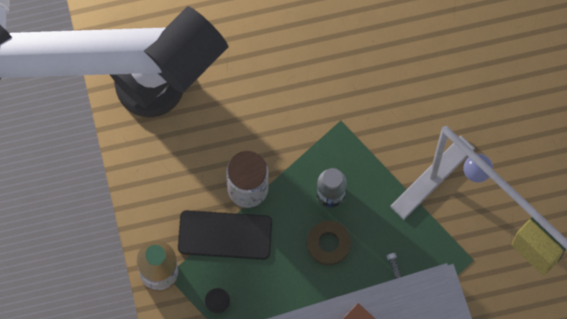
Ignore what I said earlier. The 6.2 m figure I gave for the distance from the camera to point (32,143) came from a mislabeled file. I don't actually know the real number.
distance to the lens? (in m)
5.4 m.

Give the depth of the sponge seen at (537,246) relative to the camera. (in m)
4.1 m.

